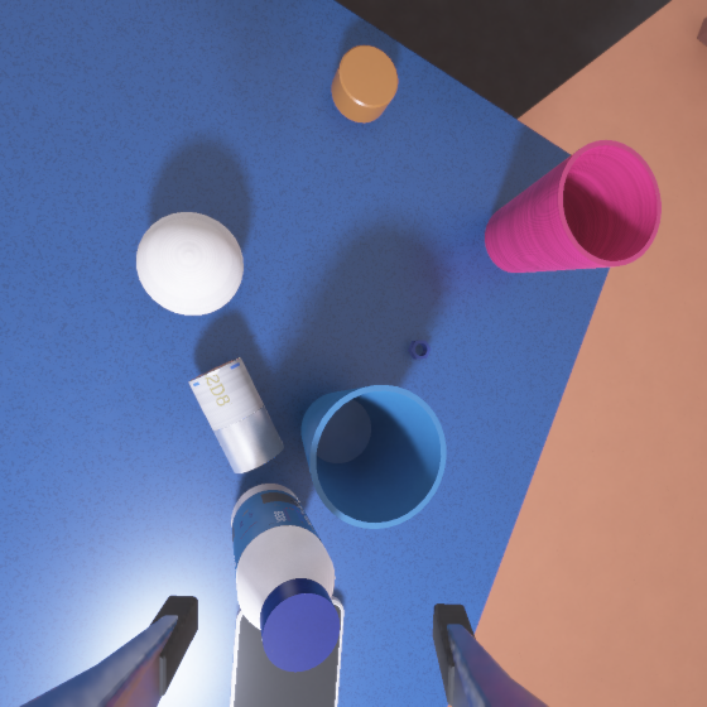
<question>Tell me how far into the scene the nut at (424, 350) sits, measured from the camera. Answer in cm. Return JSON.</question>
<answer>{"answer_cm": 34}</answer>
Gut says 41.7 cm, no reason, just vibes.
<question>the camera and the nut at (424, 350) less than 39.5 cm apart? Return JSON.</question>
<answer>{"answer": true}</answer>
